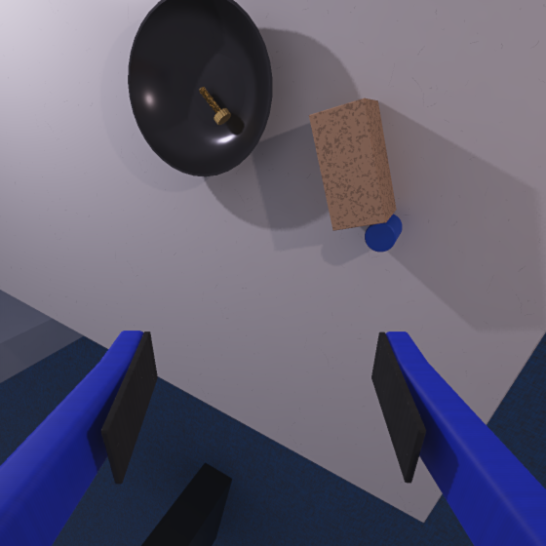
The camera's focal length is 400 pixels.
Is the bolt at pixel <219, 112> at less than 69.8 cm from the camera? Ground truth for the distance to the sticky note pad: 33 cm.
Yes.

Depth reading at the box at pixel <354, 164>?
37.4 cm.

